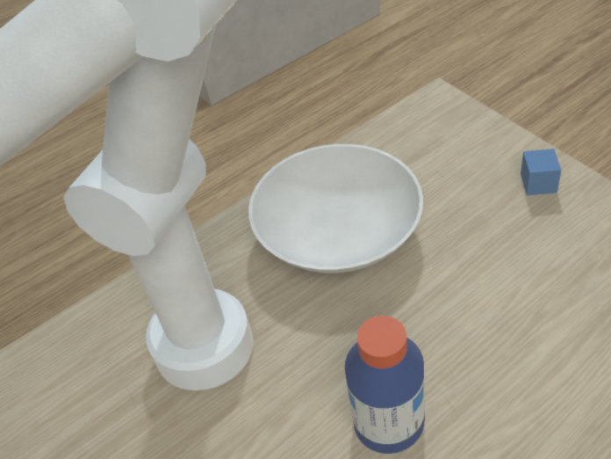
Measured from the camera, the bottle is 461 mm away.
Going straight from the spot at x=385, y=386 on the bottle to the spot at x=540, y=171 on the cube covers 281 mm.
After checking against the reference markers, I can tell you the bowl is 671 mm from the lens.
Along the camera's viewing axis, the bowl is 671 mm out.
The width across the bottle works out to 48 mm.
